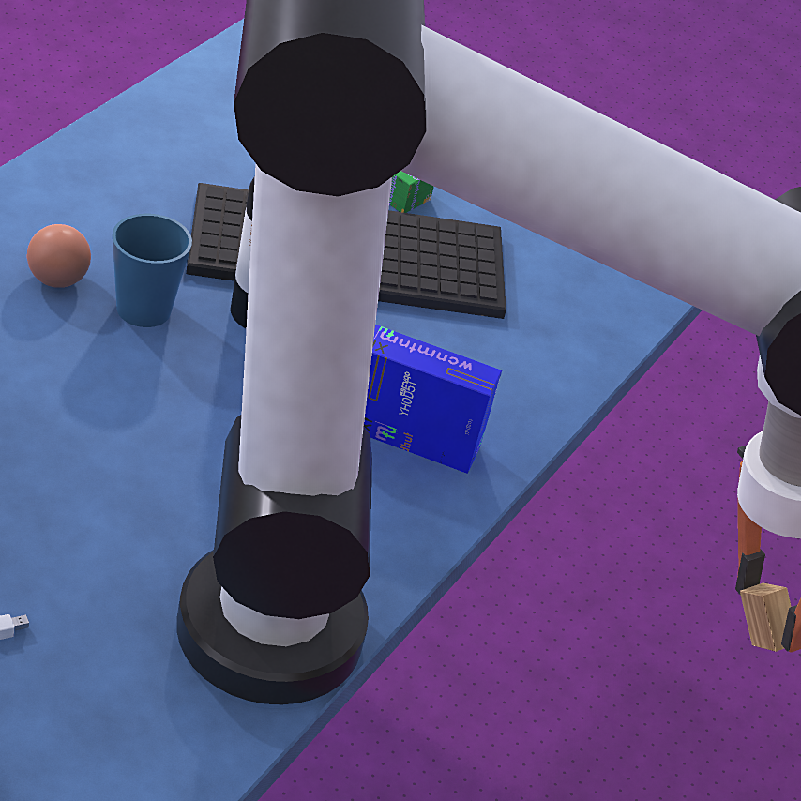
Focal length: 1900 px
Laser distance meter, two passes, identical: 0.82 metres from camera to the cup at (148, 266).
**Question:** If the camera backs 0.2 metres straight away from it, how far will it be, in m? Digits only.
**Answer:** 1.02

